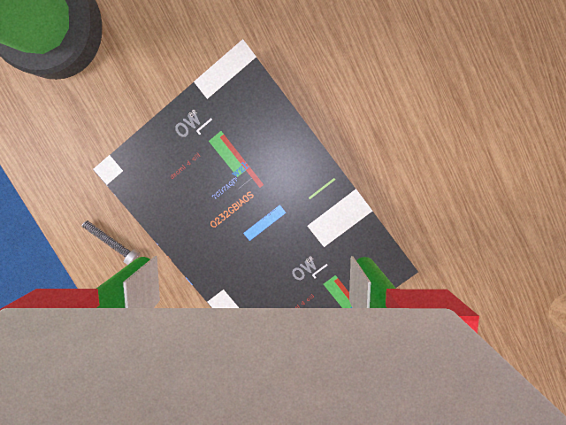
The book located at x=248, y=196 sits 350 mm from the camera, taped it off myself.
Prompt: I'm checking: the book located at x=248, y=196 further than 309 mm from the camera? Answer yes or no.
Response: yes

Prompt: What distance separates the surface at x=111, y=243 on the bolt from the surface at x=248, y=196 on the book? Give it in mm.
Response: 174 mm

